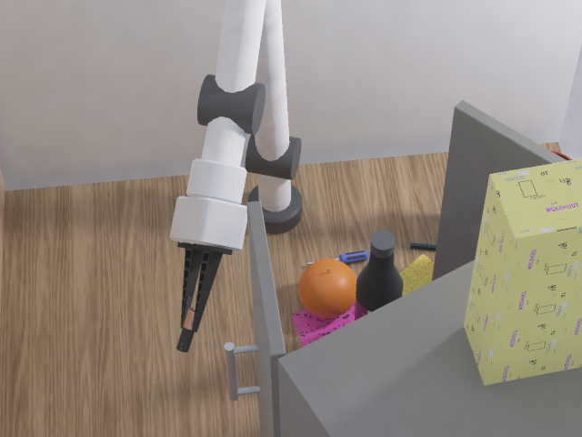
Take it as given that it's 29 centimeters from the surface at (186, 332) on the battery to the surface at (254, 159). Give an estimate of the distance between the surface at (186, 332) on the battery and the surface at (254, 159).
29 centimeters.
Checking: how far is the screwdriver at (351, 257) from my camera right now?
144.3 centimeters.
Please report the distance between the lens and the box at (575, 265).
79.1 centimeters.
